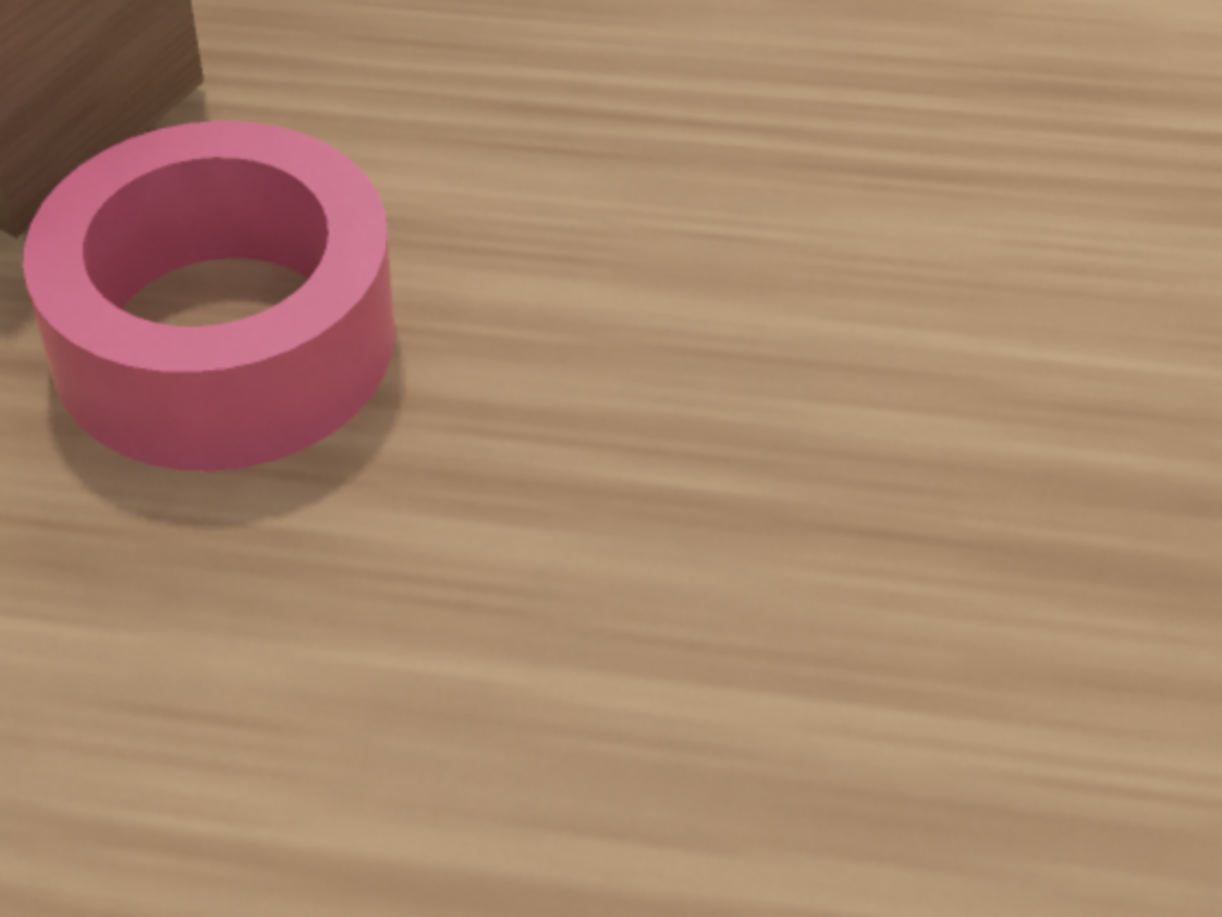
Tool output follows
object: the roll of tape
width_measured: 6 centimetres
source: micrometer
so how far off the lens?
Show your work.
Actual span = 6.0 cm (your figure)
Endpoints: (34, 309), (390, 282)
Span in pixels = sqrt((390 - 34)^2 + (309 - 282)^2) = 357 px
Focal length ≈ 1870 px
Depth = focal length * actual span / span in pixels = 1870 * 6.0 / 357 = 31.4 cm
